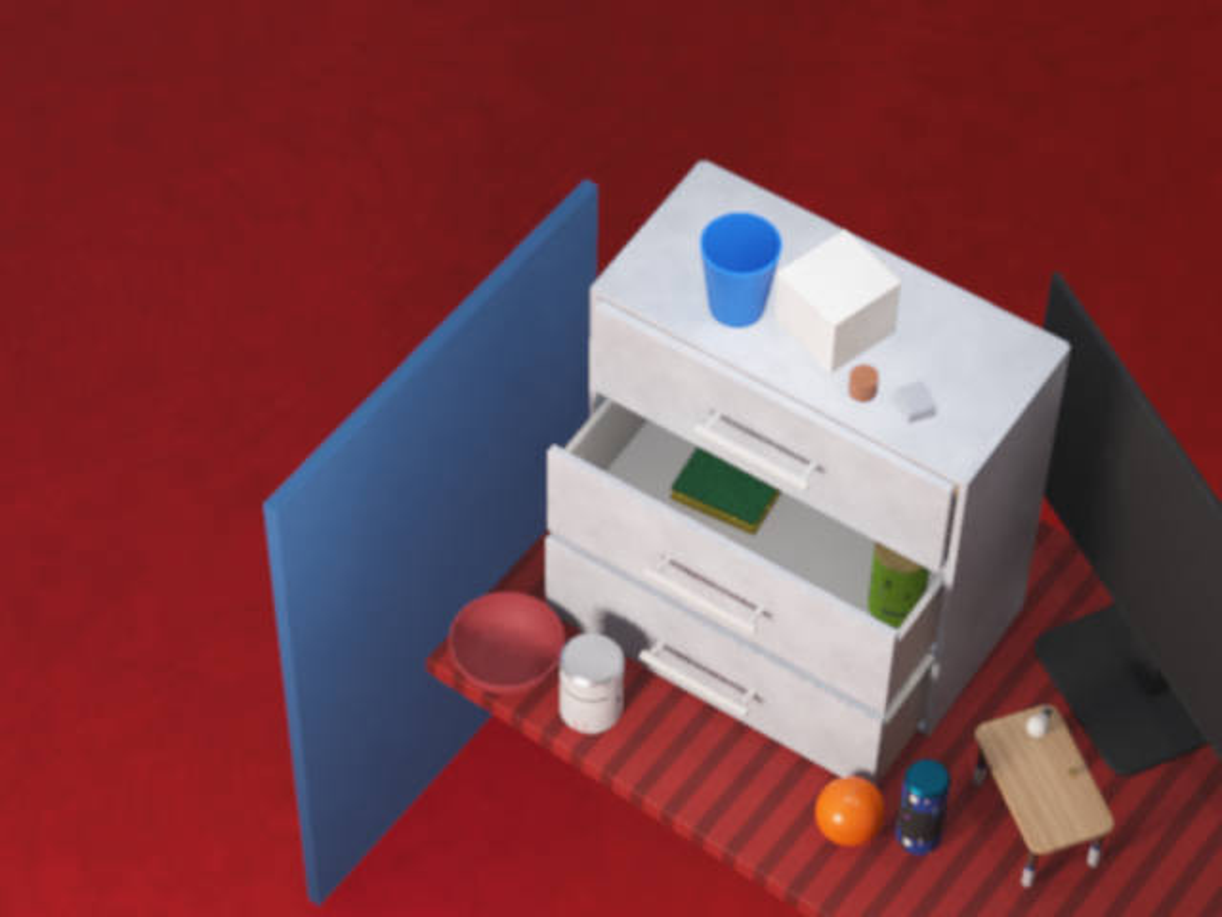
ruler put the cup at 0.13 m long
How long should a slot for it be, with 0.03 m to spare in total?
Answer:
That comes to 0.16 m.
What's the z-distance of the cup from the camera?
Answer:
That's 4.12 m.
